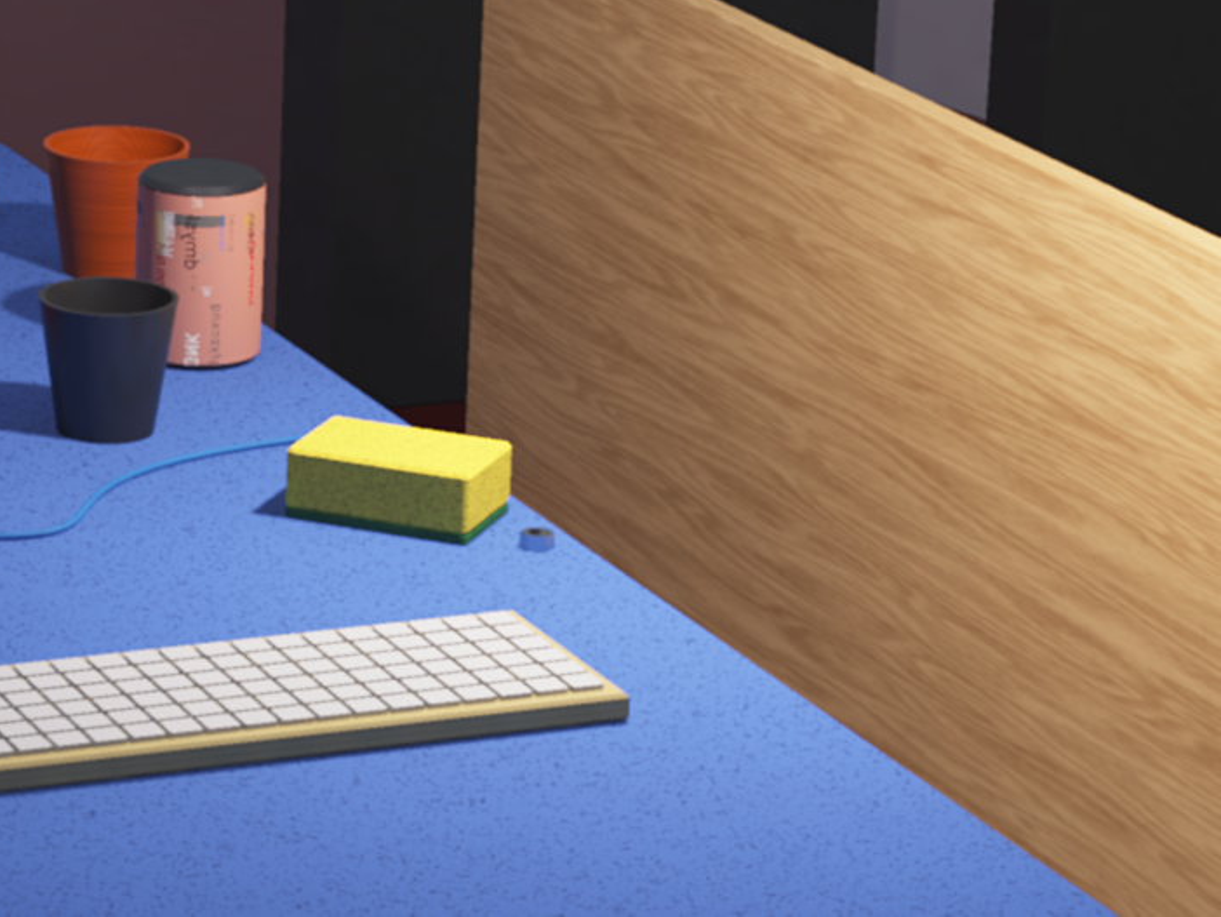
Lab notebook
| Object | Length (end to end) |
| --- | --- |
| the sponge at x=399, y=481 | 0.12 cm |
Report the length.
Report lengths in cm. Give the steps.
0.12 cm can't be right, so I'll go by the picture.
Distance ≈ 307.1 cm
Endpoints: (287, 464), (509, 497)
Span in the image = √((509 - 287)² + (497 - 464)²) = 224 px
Focal length ≈ 5780 px
Actual span = distance × span in the image / focal length = 307.1 × 224 / 5780 = 11.9 cm
